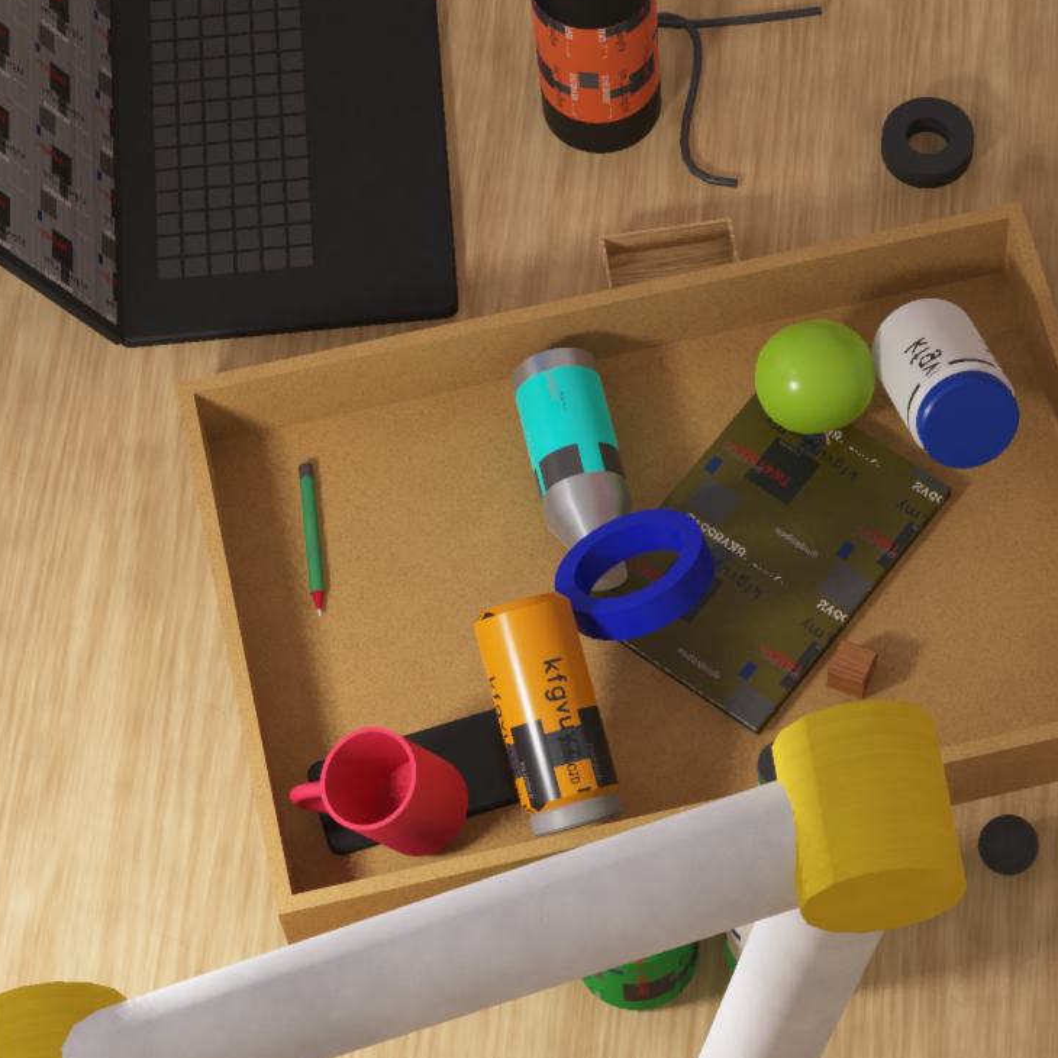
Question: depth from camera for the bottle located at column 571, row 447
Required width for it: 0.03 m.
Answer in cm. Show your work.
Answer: True size: about 5.8 cm
Edges: (531, 456), (614, 435)
Apparent size = sqrt((614 - 531)^2 + (456 - 435)^2) = 86 px
Focal length: about 3510 px
Depth = focal length * true size / apparent size = 3510 * 5.8 / 86 = 236.7 cm
